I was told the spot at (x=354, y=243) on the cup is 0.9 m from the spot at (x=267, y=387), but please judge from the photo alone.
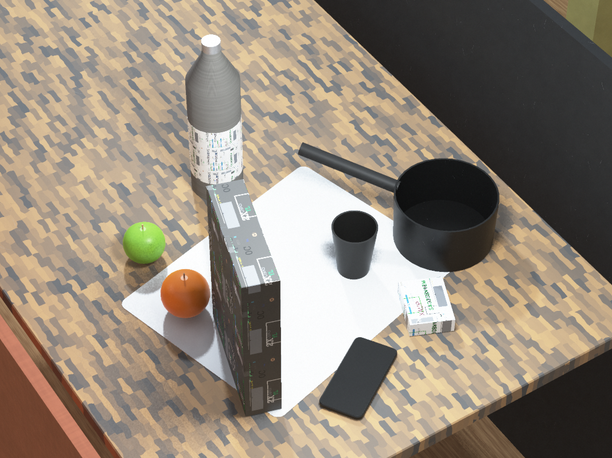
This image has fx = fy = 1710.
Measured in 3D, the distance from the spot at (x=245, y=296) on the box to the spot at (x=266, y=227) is 0.5 m.
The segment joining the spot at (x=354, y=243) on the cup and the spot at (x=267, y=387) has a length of 0.3 m.
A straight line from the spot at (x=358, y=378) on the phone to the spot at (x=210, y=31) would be 0.9 m long.
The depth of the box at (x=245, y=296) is 2.4 m.
